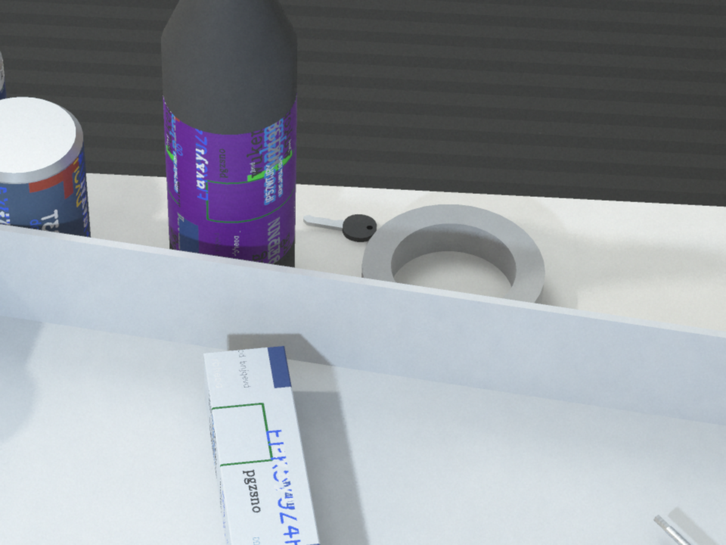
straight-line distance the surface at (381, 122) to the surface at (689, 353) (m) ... 1.54
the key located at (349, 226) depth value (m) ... 1.45
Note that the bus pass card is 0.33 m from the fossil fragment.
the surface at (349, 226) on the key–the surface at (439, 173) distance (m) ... 1.32
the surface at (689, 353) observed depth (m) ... 1.3
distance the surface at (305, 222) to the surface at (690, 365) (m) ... 0.28
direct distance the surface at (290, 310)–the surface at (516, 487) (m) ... 0.17
